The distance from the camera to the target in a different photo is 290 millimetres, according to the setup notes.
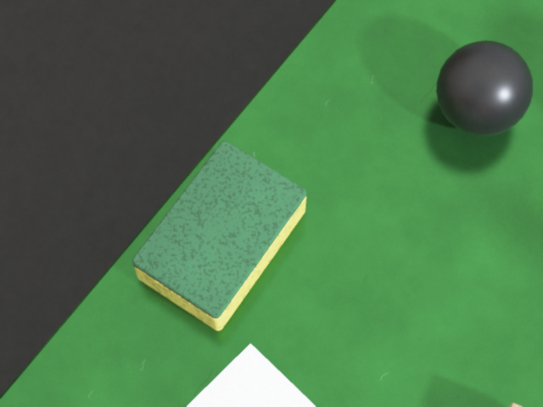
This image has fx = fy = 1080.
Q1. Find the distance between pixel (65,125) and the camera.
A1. 1573 millimetres.

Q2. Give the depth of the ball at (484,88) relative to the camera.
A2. 727 millimetres.

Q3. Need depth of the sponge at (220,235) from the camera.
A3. 716 millimetres.

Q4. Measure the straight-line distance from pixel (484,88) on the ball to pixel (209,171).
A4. 194 millimetres.

